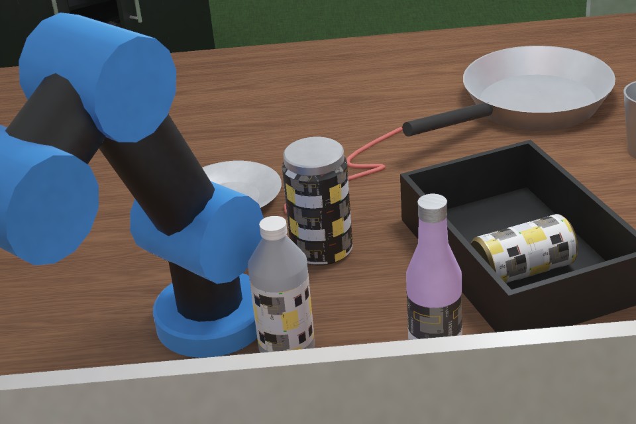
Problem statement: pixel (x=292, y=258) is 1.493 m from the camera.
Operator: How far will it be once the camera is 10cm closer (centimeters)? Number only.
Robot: 139.3
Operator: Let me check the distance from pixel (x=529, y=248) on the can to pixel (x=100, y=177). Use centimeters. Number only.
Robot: 83.2
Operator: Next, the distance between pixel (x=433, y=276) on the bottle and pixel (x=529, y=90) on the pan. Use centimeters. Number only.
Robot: 90.1
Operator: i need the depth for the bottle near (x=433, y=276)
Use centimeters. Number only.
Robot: 140.6
